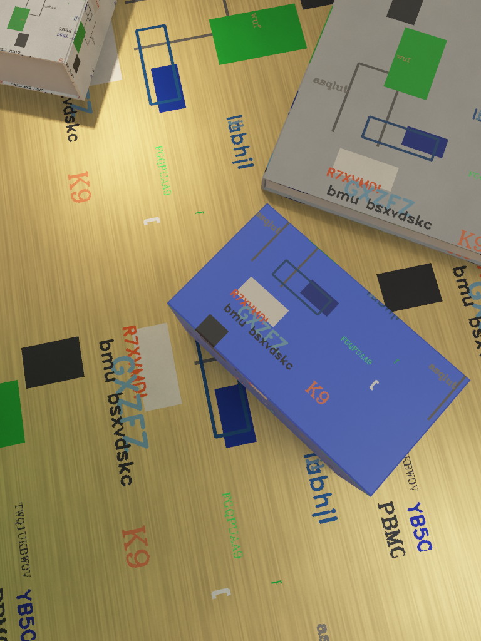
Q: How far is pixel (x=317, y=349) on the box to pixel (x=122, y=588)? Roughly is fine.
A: 18 centimetres
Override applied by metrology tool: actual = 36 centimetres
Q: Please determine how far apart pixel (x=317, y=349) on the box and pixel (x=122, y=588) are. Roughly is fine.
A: 36 centimetres
